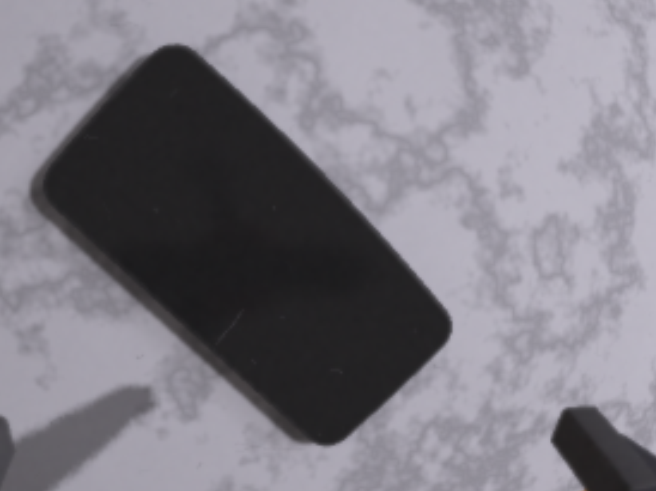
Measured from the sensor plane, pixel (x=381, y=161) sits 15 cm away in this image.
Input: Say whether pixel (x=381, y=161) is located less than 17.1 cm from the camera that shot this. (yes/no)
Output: Yes
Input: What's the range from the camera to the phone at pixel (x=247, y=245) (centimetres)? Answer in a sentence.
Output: It's 13.9 cm away.
